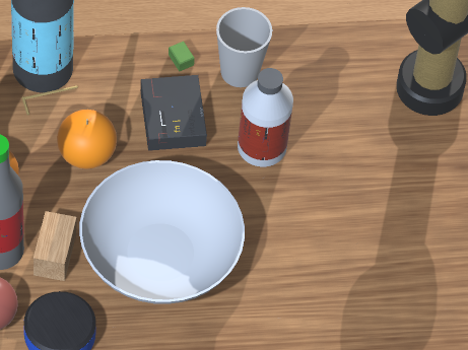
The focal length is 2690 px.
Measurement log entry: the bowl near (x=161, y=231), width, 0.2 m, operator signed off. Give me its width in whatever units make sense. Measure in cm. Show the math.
True size = 20.0 cm (your figure)
Answer: 20.0 cm
